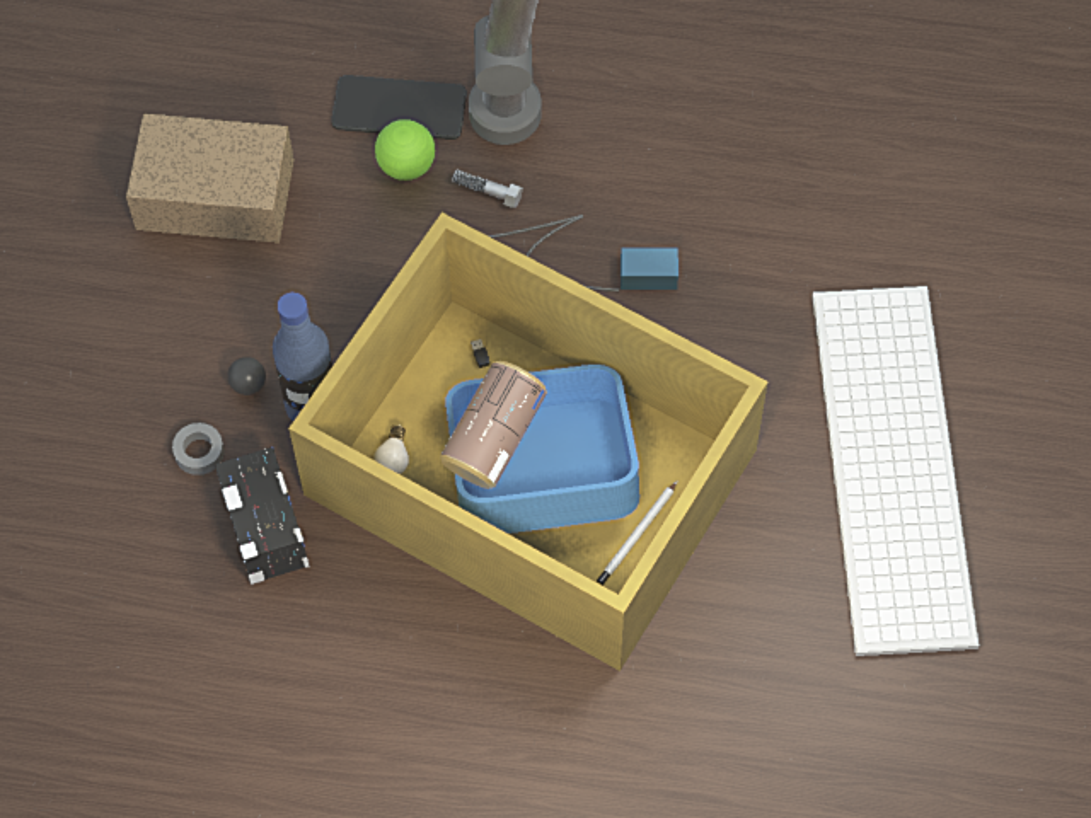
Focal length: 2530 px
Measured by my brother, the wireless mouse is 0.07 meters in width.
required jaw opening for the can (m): 0.07
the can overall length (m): 0.13
